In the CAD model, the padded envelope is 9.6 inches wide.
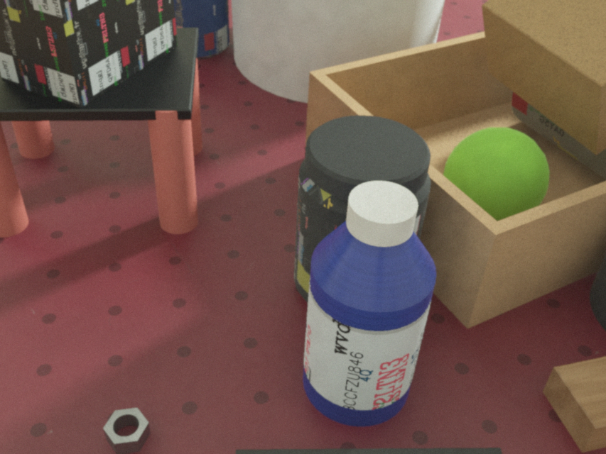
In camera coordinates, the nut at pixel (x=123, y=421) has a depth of 13.7 inches.
